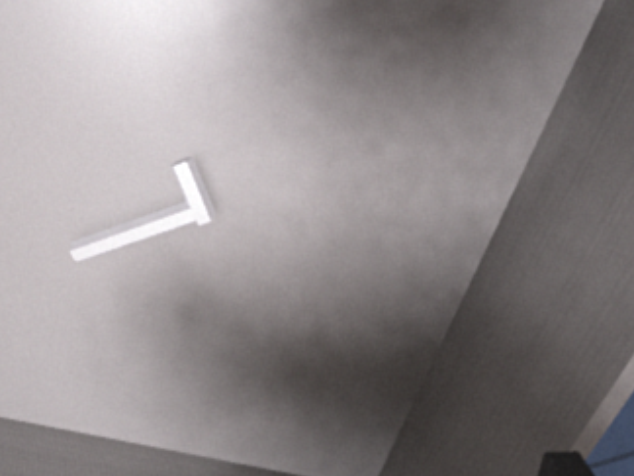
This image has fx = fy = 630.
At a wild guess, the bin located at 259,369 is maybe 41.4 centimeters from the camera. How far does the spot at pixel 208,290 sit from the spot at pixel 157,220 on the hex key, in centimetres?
3.1

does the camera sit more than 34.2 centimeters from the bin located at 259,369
no

